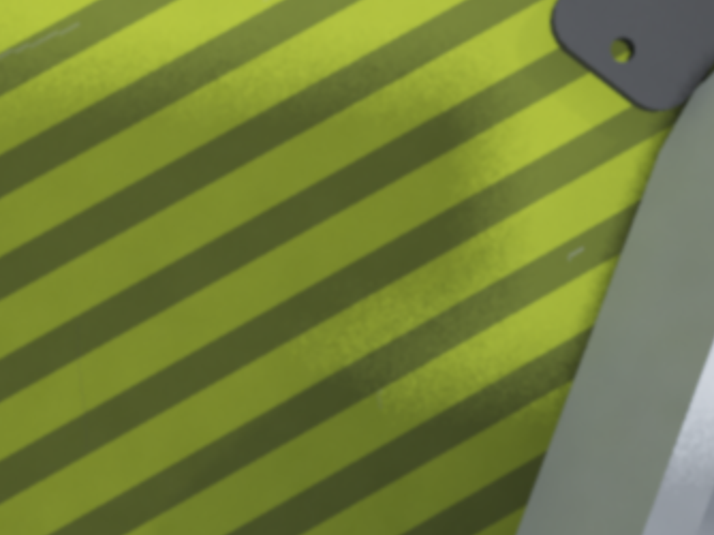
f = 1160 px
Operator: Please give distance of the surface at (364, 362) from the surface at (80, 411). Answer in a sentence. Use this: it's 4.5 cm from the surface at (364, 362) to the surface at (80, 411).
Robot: The vector from the surface at (364, 362) to the surface at (80, 411) has a length of 4.5 cm.
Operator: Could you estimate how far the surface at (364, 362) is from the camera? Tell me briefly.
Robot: The depth at the surface at (364, 362) is 18.3 cm.
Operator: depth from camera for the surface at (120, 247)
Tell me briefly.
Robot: The depth of the surface at (120, 247) is 18.2 cm.
